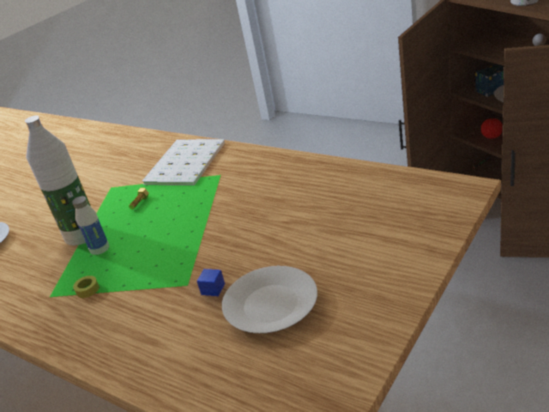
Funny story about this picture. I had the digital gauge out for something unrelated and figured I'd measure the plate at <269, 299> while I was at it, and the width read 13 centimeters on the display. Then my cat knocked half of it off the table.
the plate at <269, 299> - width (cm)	13
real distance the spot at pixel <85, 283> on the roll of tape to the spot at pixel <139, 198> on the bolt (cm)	22
